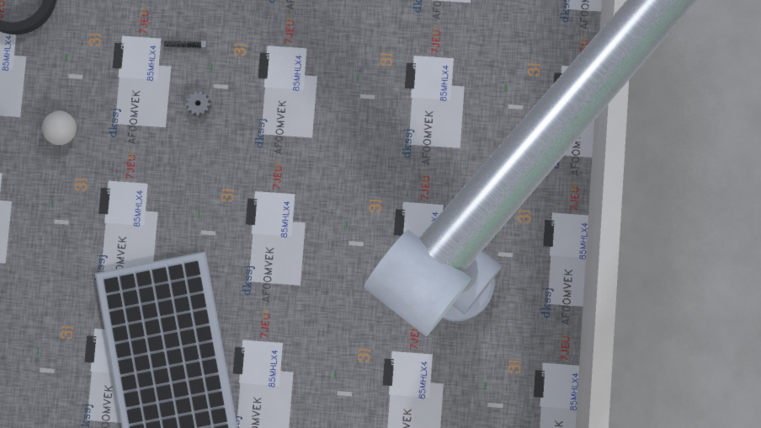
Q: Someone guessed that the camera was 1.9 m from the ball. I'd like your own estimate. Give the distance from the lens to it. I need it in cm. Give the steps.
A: Real size ~ 3.9 cm
Edge pixels: (42, 128), (76, 128)
Apparent size = 76 - 42 = 34 px
Focal length ~ 2290 px
Distance = focal length * real size / apparent size = 2290 * 3.9 / 34 = 262.7 cm
